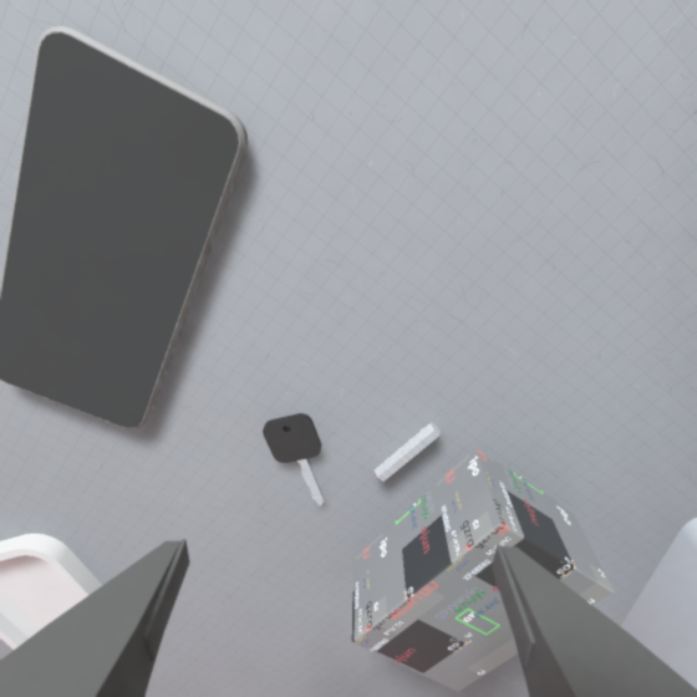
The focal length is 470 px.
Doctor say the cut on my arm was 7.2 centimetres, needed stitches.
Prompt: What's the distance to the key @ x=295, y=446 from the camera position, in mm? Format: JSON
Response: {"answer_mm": 240}

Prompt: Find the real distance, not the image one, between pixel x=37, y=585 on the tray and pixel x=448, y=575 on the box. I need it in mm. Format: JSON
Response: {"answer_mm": 261}

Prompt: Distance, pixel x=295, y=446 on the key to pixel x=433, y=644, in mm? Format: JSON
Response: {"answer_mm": 122}

